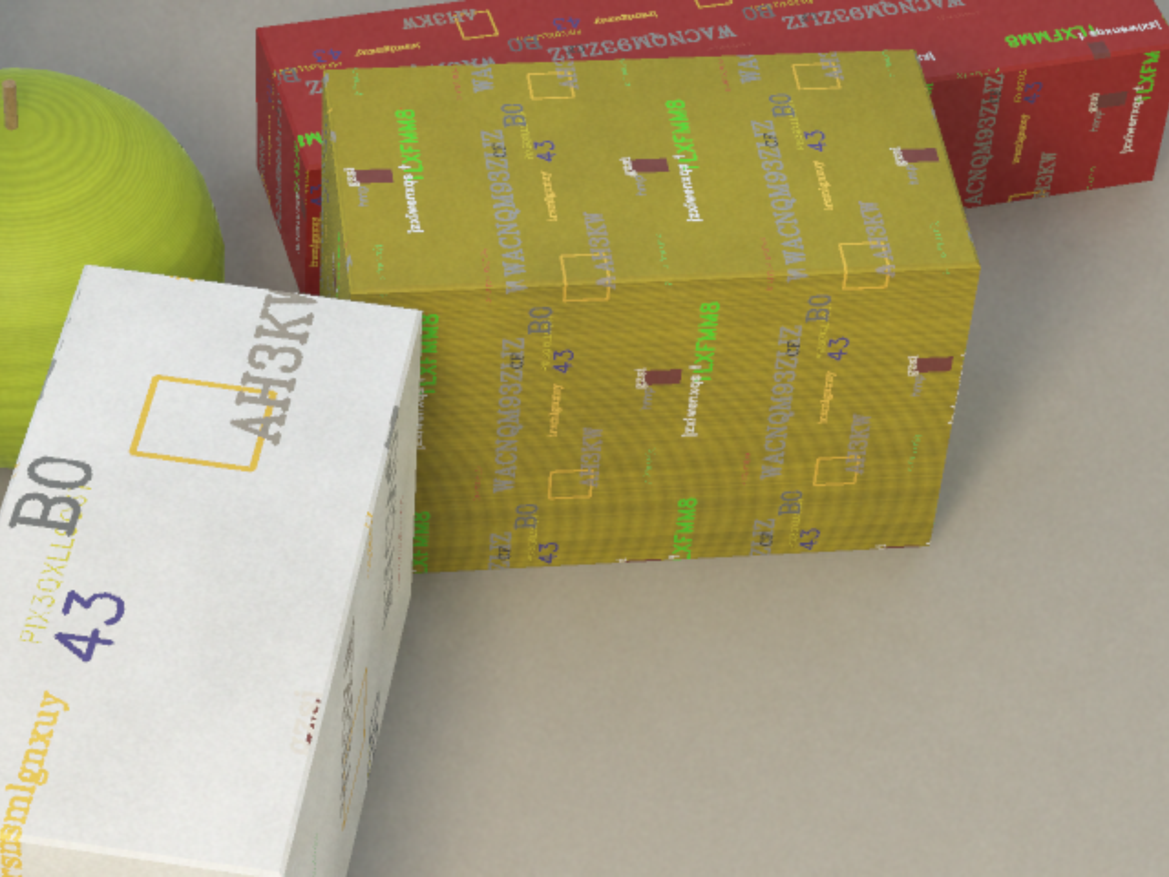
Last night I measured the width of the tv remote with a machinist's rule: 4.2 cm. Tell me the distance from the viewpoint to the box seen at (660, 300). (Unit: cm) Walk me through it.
Actual size ≈ 10.2 cm
Endpoints: (423, 319), (975, 300)
Apparent size = √((975 − 423)² + (319 − 300)²) = 552 px
Focal length ≈ 3710 px
Depth = focal length × actual size / apparent size = 3710 × 10.2 / 552 = 68.6 cm
